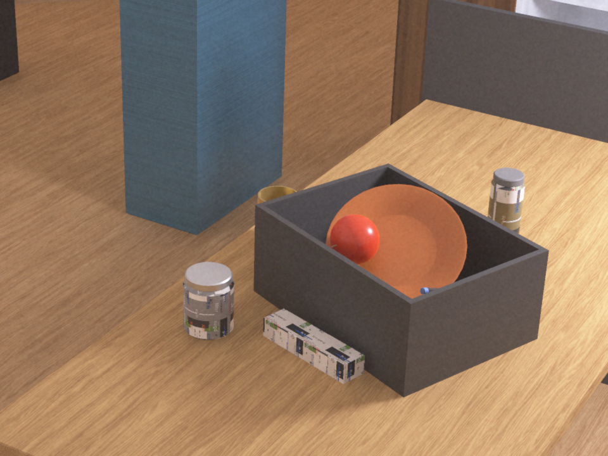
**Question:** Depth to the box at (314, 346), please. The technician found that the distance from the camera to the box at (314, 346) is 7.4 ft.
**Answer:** 7.4 ft

